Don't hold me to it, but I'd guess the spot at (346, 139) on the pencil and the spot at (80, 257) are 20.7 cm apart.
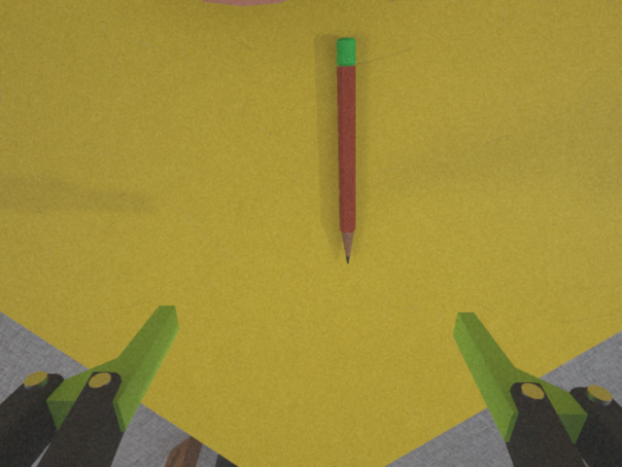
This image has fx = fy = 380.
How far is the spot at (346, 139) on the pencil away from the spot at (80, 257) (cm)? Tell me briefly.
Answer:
Straight line: 15.6 cm.
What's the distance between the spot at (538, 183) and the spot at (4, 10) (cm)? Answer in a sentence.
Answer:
They're about 25 cm apart.
